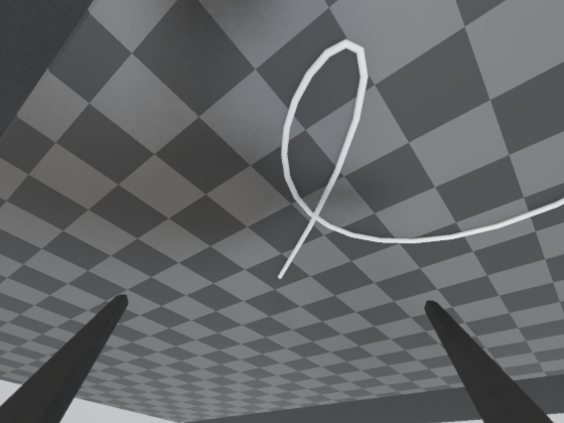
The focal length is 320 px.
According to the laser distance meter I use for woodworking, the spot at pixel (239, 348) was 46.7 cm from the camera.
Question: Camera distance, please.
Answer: 46.7 cm.

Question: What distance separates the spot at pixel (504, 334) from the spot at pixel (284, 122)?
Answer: 39.3 cm.

